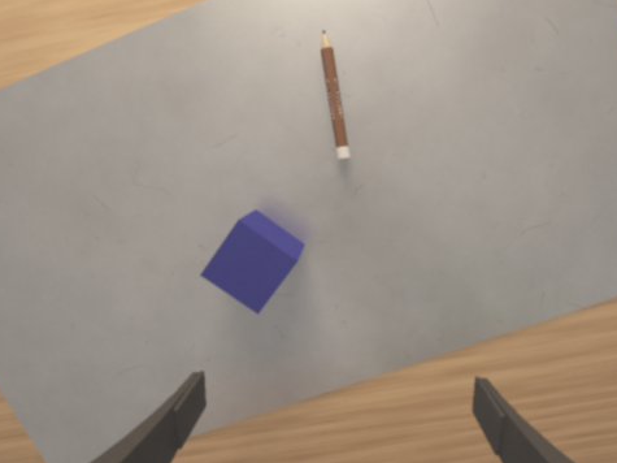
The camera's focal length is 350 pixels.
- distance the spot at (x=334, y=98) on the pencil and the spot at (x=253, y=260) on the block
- 5 inches
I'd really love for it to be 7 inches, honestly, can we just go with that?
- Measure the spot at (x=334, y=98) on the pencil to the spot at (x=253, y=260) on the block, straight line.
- 5 inches
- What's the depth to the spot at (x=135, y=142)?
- 11 inches
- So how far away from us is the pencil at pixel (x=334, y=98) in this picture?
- 9.8 inches
